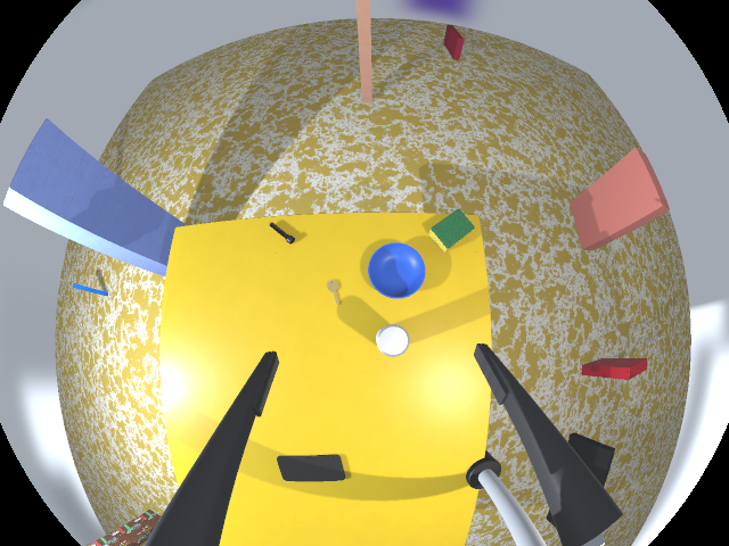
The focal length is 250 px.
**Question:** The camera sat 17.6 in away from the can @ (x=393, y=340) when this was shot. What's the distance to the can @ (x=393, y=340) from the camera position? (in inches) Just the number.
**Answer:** 17.6

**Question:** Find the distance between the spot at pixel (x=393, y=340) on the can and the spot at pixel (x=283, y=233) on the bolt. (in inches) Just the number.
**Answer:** 16.9

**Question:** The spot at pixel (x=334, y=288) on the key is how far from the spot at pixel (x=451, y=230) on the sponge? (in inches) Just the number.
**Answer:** 13.7

